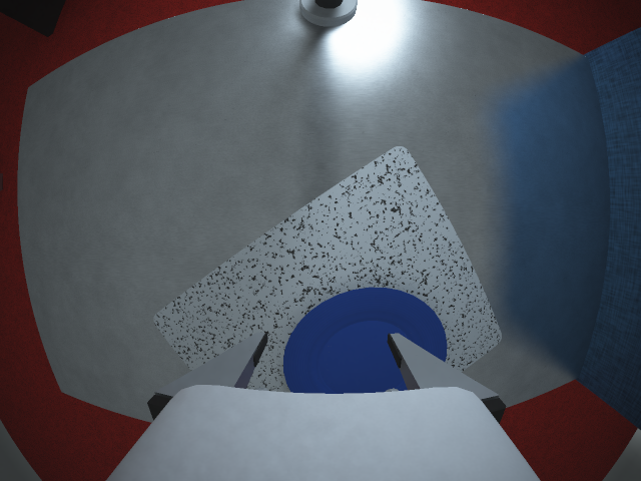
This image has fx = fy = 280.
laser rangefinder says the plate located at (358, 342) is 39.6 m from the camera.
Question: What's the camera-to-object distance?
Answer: 39.6 m can't be right. It looks like about 39.6cm.

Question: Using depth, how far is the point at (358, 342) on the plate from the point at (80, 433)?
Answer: Approx. 243.1cm

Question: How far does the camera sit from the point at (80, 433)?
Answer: Approx. 118cm

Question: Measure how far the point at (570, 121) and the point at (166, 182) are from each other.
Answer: Approx. 73.6cm

